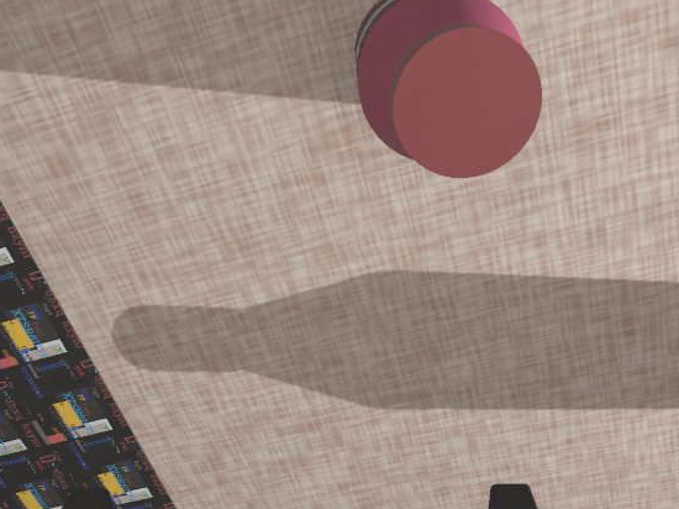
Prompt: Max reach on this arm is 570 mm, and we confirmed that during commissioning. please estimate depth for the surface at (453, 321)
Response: I'd say 271 mm.

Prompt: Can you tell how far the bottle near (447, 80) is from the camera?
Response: Maybe 116 mm.

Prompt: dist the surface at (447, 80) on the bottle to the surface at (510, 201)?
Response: About 141 mm, straight-line.

